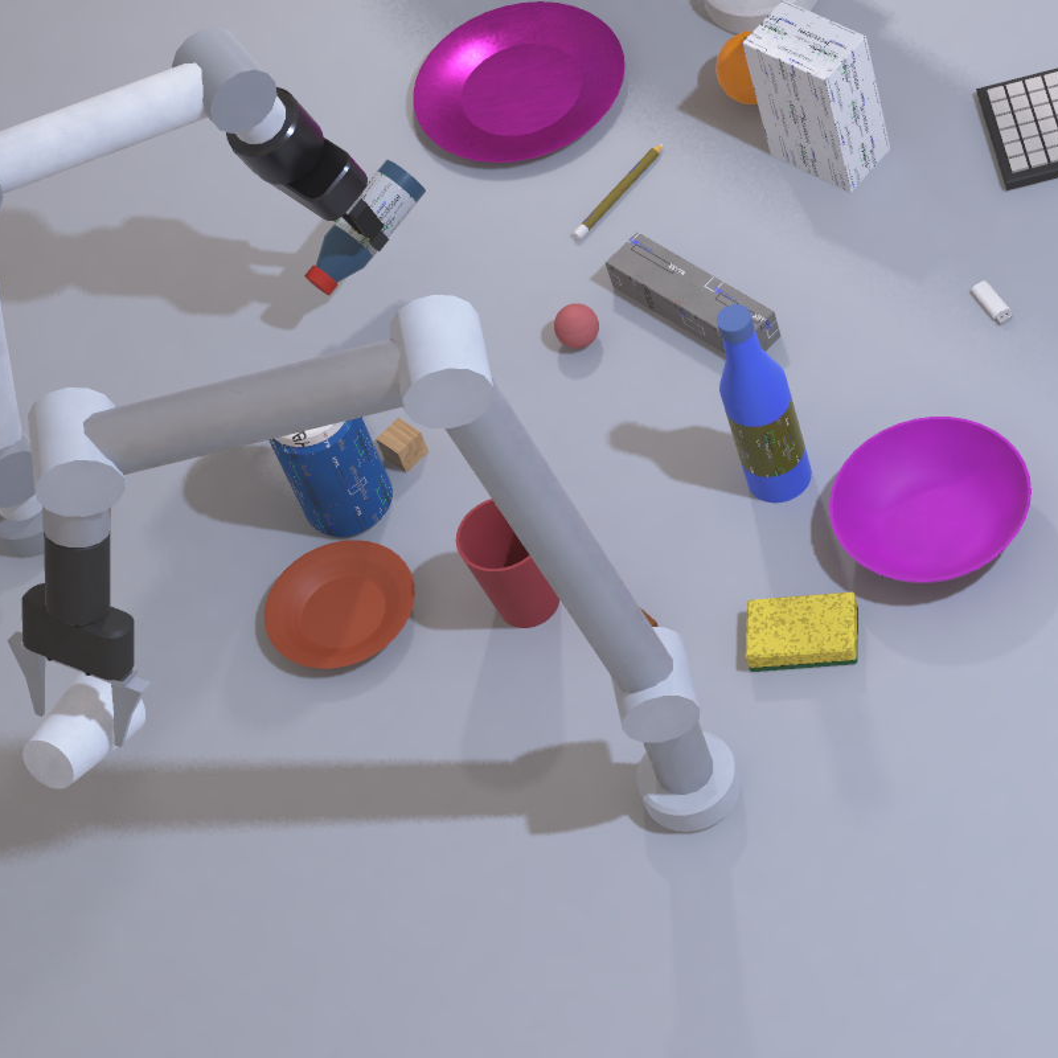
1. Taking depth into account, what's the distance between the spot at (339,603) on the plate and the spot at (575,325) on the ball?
0.35m
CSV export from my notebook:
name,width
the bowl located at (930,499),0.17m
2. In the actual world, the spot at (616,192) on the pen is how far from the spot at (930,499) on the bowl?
0.48m
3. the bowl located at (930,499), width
0.17m
